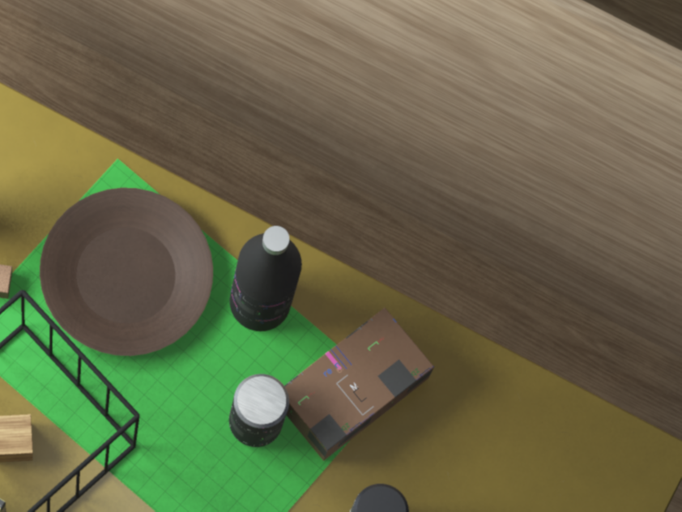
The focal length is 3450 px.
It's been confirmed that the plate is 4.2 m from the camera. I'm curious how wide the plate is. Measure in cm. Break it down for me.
Depth = 420.0 cm, as given
Edges: (40, 271), (212, 271)
Size in the image = 212 − 40 = 172 px
Physical size = depth × size in the image ÷ focal length = 420.0 × 172 ÷ 3450 = 20.9 cm
